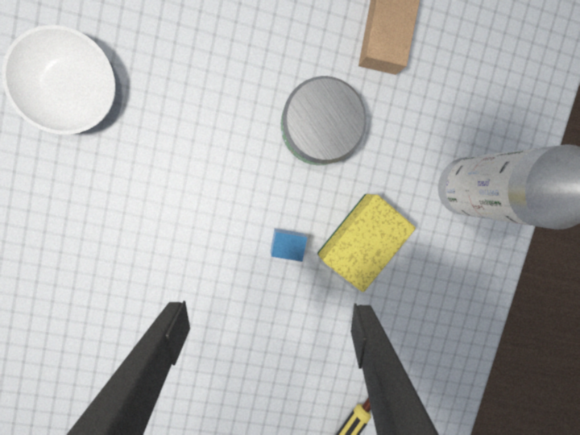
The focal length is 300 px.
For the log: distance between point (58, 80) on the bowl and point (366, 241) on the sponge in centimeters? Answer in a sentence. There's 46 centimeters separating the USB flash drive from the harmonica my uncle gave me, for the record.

A straight line from point (58, 80) on the bowl to point (366, 241) on the sponge would be 34.4cm long.

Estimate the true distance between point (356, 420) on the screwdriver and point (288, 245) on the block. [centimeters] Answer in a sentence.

Measured in 3D, the distance from point (356, 420) on the screwdriver to point (288, 245) on the block is 22.8cm.

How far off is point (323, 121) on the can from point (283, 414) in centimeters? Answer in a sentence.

The direct distance between point (323, 121) on the can and point (283, 414) works out to 34.3cm.

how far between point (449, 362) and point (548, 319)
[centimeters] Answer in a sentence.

In the real scene, point (449, 362) and point (548, 319) are separated by 136.1cm, point to point.

